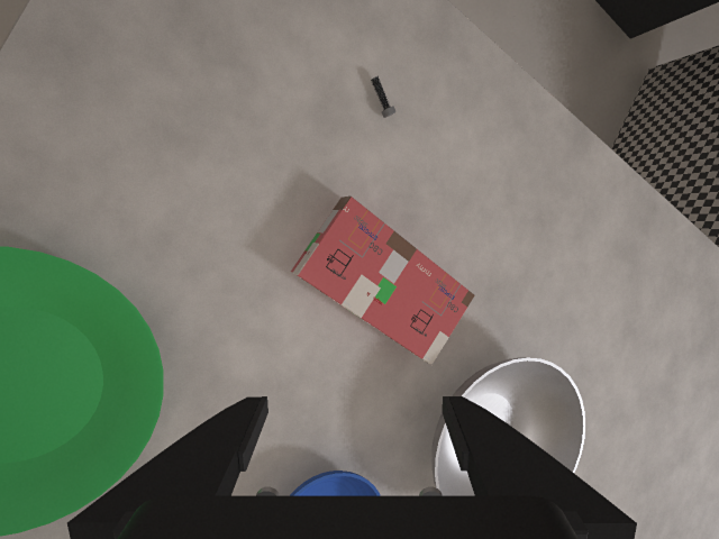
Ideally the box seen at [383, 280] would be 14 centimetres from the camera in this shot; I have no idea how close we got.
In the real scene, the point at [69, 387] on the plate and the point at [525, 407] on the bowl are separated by 44.3 centimetres, point to point.
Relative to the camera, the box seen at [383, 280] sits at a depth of 37.1 centimetres.
